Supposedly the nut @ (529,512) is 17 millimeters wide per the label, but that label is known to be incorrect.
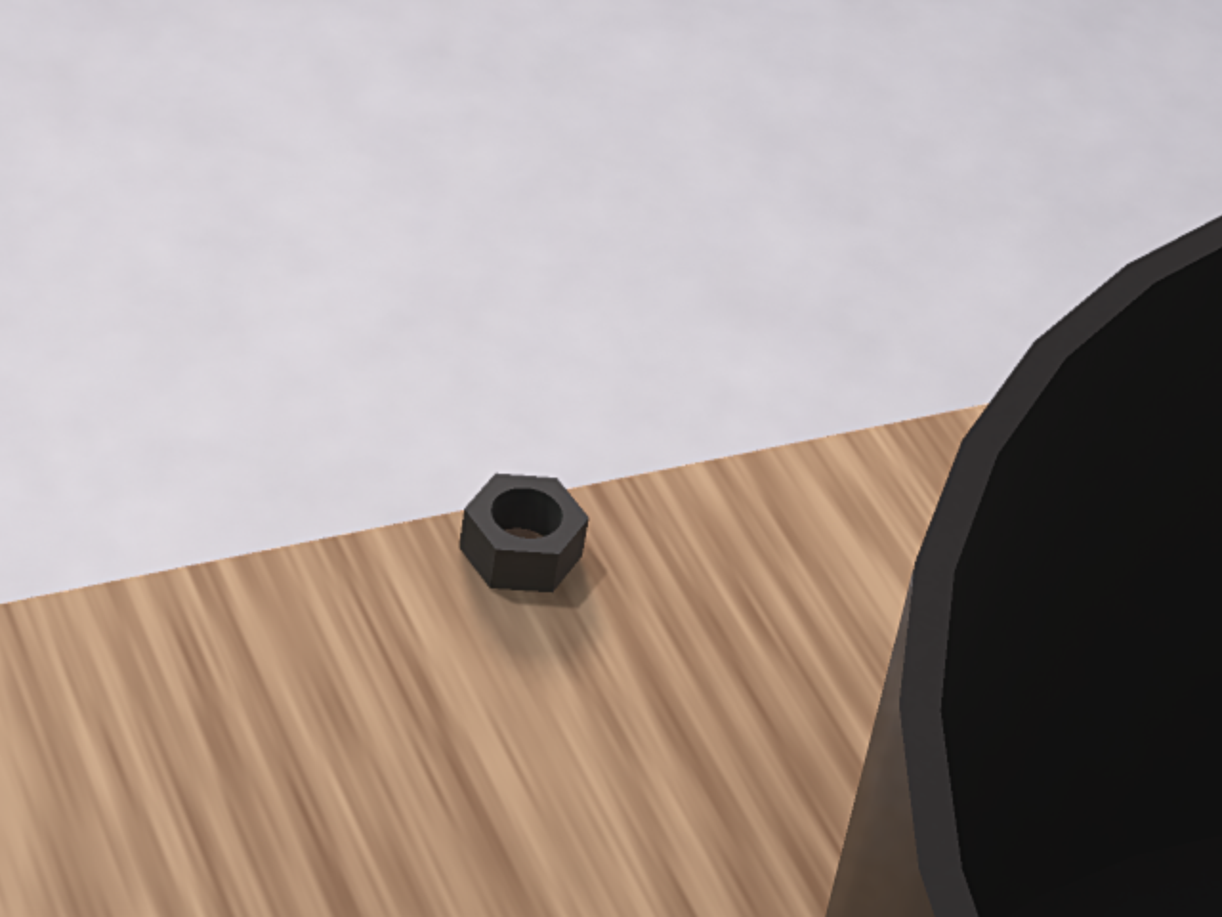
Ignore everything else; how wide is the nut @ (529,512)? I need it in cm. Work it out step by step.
Distance from the camera ≈ 34.1 cm
Edge pixels: (463, 525), (582, 540)
Apparent span = sqrt((582 - 463)^2 + (540 - 525)^2) = 120 px
Focal length ≈ 2910 px
Physical span = distance from the camera * apparent span / focal length = 34.1 * 120 / 2910 = 1.4 cm
